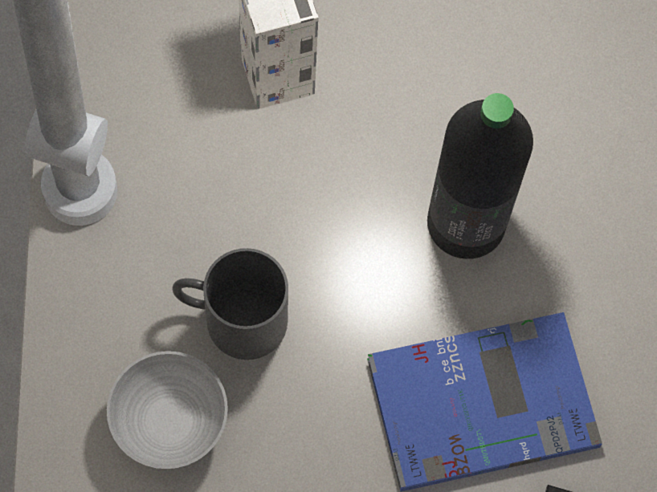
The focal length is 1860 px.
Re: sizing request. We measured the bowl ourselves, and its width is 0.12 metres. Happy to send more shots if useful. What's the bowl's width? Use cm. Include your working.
True size = 12.0 cm (given)
So the width is 12.0 cm.
